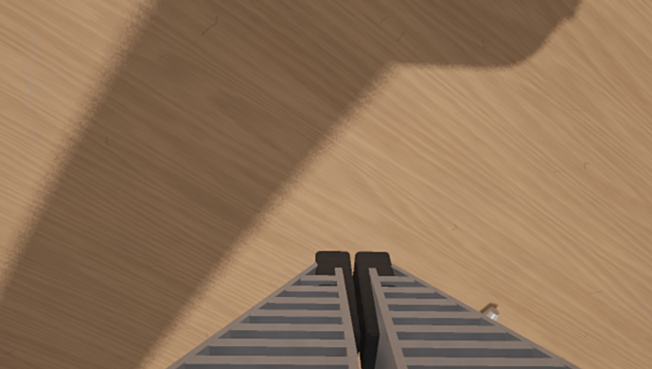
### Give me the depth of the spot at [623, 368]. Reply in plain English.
The depth is 292mm.

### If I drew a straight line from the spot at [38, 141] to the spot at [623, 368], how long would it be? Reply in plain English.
Straight line: 334mm.

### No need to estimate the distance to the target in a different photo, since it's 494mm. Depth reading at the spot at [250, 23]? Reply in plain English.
It's about 179mm away.

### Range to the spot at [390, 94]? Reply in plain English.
The spot at [390, 94] sits about 195mm away.

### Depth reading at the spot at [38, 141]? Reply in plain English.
Approximately 204mm.

